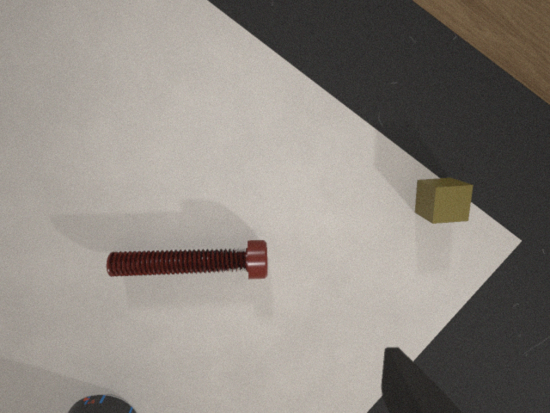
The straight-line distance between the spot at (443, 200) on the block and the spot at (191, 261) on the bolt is 0.158 m.
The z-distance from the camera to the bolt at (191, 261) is 0.201 m.
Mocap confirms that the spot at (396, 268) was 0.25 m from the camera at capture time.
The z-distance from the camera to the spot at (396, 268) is 0.25 m.
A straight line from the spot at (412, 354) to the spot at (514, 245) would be 0.119 m long.
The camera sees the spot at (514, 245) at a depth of 0.252 m.
